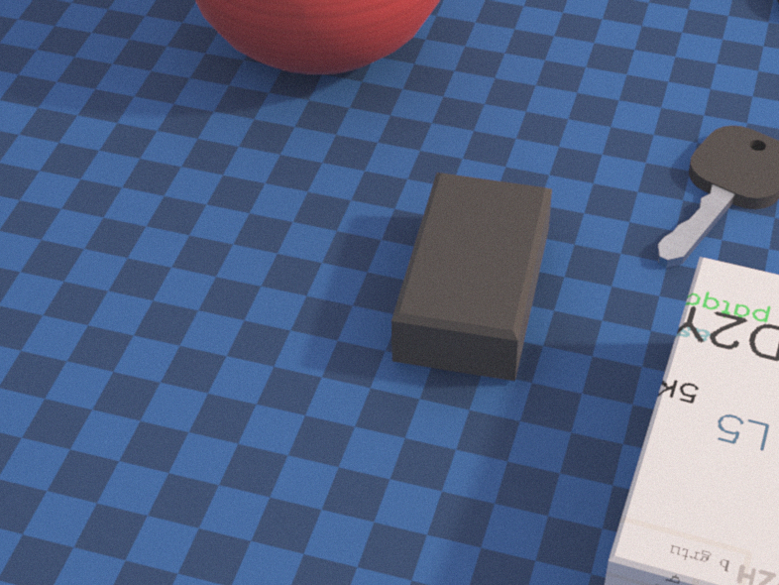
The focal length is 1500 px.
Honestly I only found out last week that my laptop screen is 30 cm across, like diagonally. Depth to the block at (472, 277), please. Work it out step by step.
Real size ≈ 2.7 cm
Endpoints: (409, 261), (534, 288)
Size in the image = √((534 - 409)² + (288 - 261)²) = 128 px
Distance from the camera = focal length × real size / size in the image = 1500 × 2.7 / 128 = 31.6 cm
